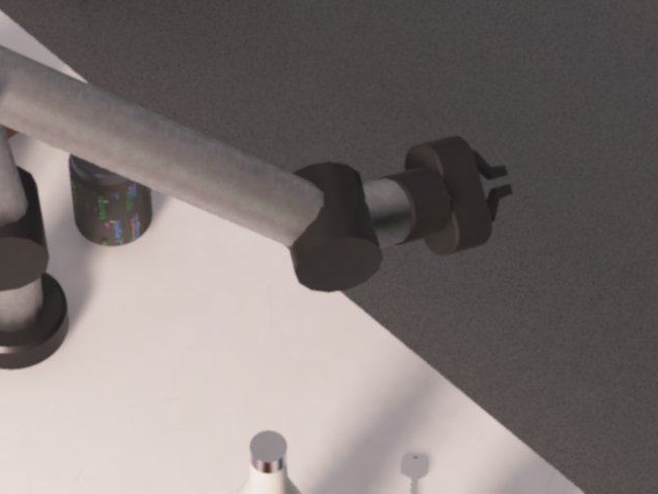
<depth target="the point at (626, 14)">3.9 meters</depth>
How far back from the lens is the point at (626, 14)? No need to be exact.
The depth is 3.9 meters.
